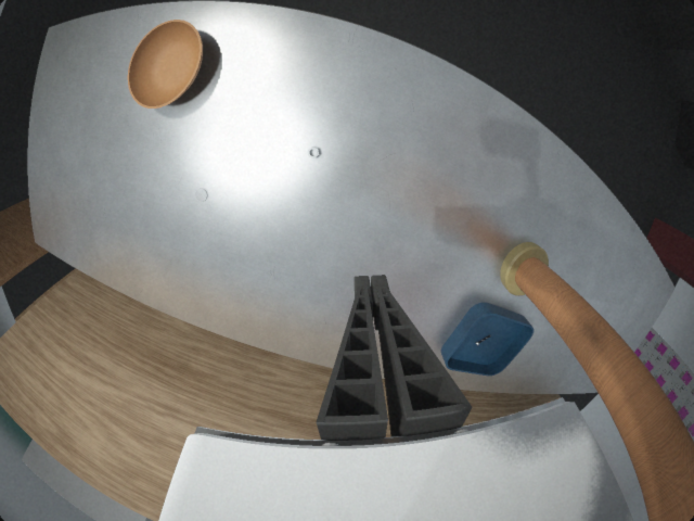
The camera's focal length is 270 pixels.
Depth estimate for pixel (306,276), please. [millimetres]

about 376 mm

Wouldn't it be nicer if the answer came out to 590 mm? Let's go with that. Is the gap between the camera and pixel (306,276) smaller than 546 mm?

yes

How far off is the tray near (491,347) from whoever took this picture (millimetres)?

about 448 mm

